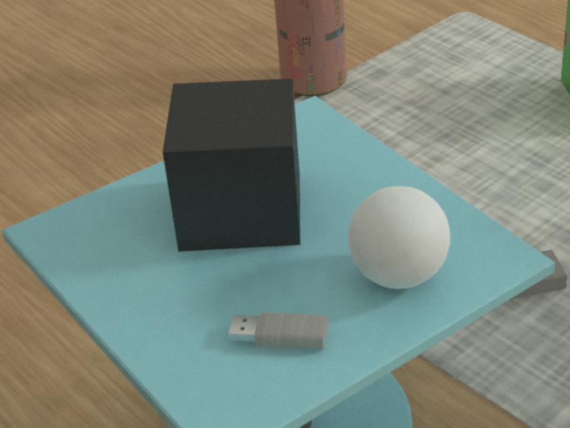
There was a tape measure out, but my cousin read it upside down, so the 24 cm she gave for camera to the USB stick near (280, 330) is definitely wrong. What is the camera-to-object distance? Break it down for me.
Real span ≈ 4.3 cm
Opposite edges: (230, 327), (326, 332)
Span in the image = √((326 − 230)² + (332 − 327)²) = 96 px
Focal length ≈ 1160 px
Depth = focal length × real span ÷ span in the image = 1160 × 4.3 ÷ 96 = 52.0 cm
